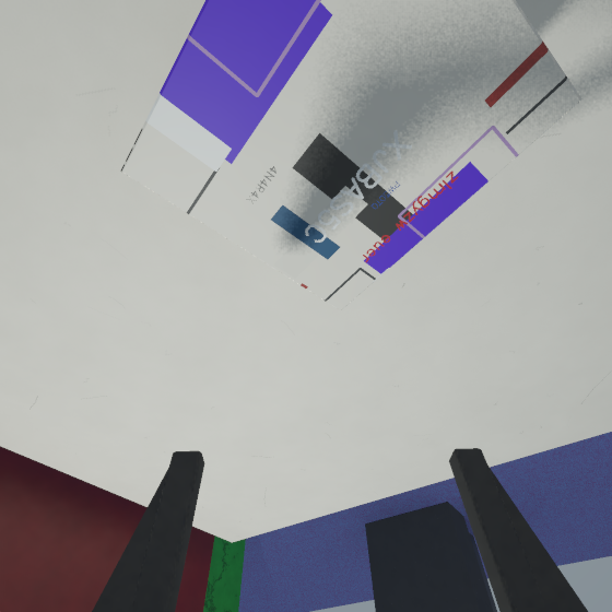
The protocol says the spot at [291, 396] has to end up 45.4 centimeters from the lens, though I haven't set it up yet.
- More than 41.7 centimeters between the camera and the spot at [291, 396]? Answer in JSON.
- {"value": false}
